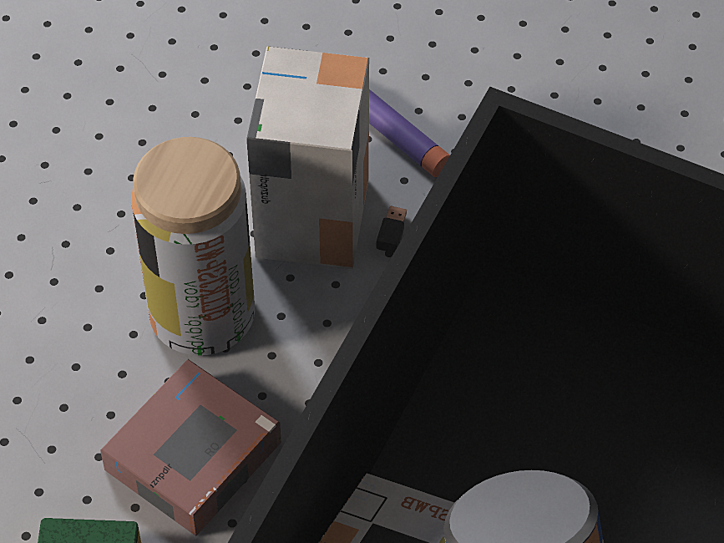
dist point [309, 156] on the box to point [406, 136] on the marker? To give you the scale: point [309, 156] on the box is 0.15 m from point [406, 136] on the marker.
0.15 m

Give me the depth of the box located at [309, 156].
The camera is 1.28 m from the box located at [309, 156].

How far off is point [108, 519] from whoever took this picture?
The depth is 1.27 m.

